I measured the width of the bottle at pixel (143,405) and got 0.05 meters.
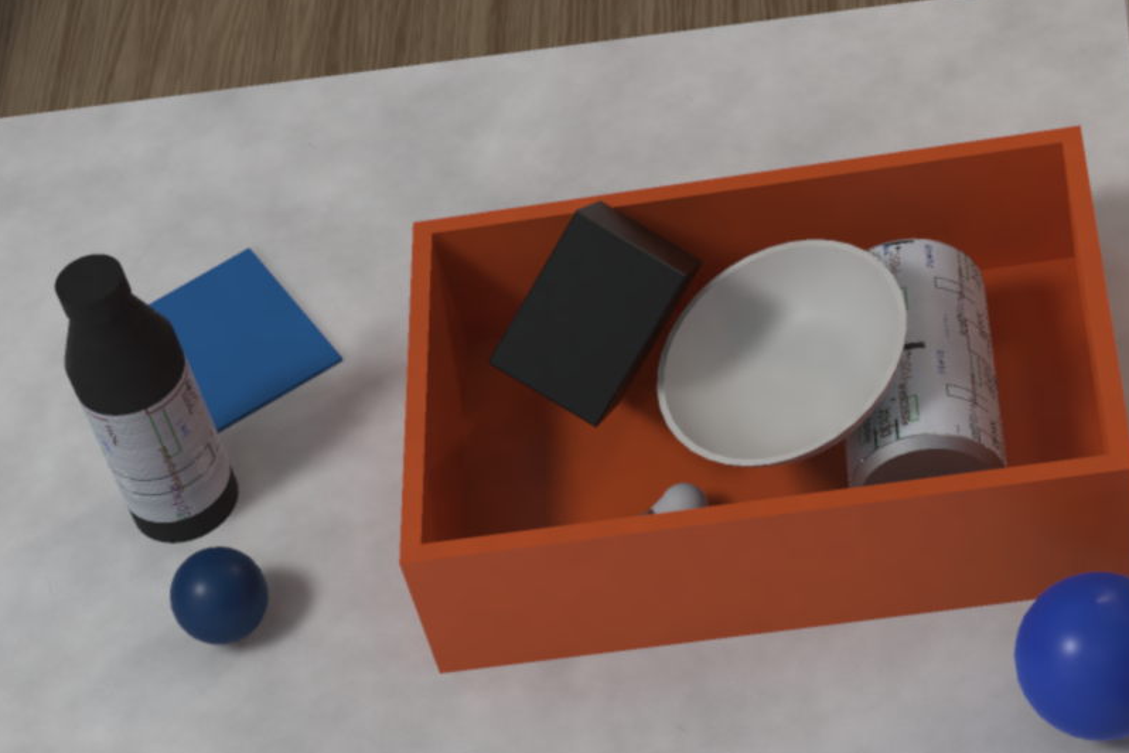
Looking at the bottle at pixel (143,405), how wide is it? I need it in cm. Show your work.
Actual size = 5.0 cm, as given
No estimate is needed, so the answer is 5.0 cm.
